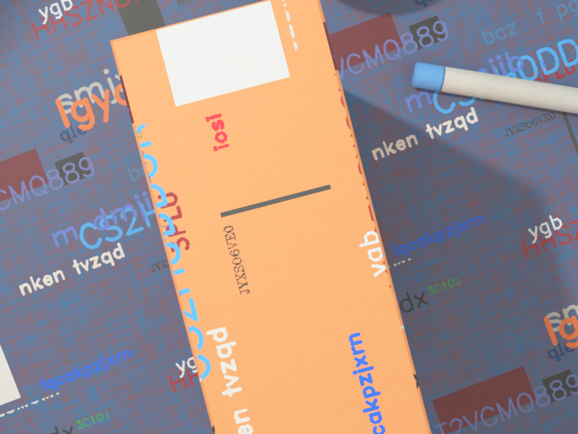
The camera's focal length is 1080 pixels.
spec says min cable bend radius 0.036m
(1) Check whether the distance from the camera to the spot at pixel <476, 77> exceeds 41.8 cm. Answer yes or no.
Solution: Yes.
